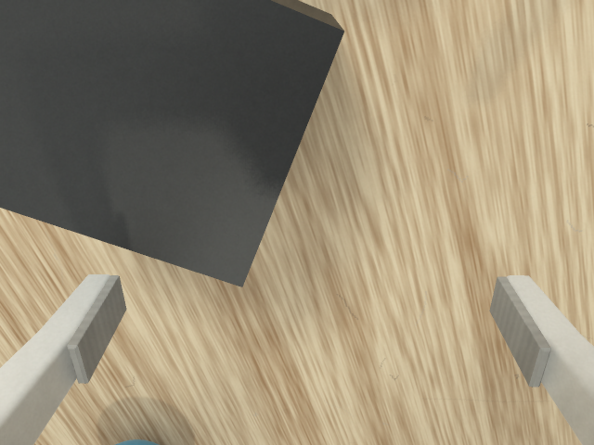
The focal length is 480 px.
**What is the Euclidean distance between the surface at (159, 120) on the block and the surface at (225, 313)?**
Roughly 0.107 metres

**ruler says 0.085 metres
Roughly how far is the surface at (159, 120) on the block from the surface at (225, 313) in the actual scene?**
0.085 metres

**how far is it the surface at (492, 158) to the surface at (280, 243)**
Roughly 0.06 metres

